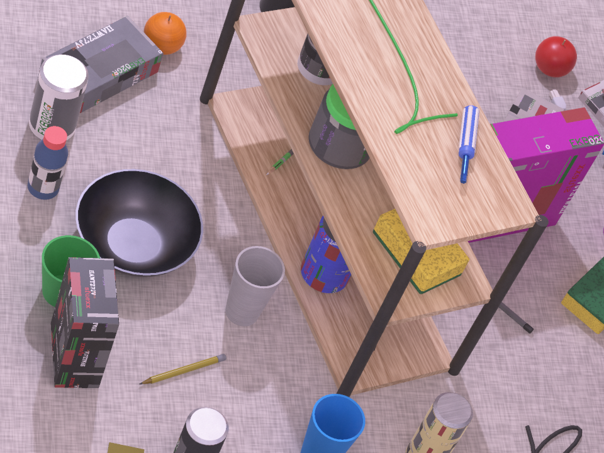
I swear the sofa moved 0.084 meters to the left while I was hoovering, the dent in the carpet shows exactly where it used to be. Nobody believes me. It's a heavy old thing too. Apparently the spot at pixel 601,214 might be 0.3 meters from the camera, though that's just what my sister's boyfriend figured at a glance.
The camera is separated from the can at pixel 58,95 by 2.7 meters.
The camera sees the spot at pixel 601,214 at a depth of 3 meters.
